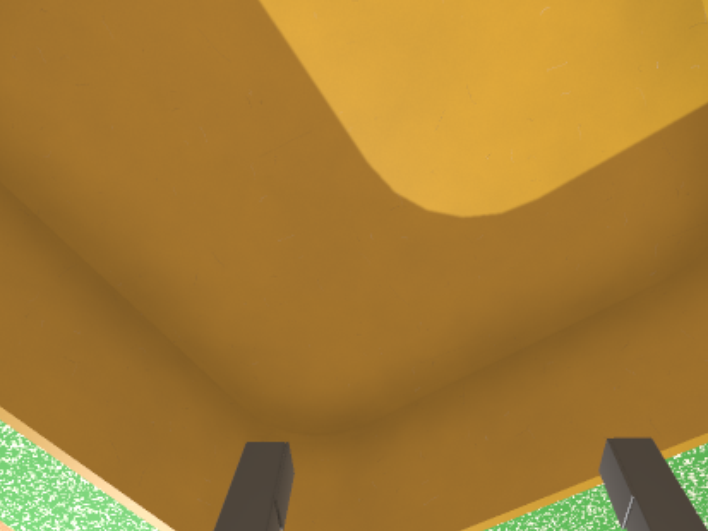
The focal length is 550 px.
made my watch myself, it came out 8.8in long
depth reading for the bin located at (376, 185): 9.4in
